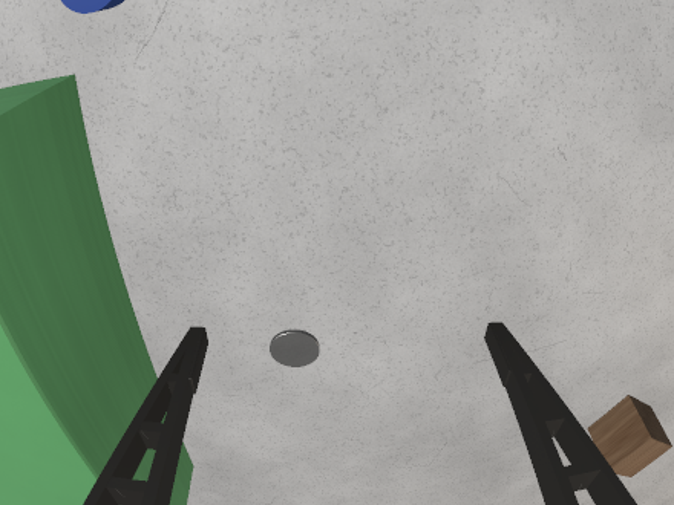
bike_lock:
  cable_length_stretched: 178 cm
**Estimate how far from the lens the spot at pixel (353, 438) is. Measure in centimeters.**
Approximately 21.3 centimetres

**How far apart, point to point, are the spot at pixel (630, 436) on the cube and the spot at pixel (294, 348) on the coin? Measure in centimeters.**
Approximately 18.3 centimetres

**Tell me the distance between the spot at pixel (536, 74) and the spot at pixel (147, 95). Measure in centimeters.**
Approximately 11.3 centimetres

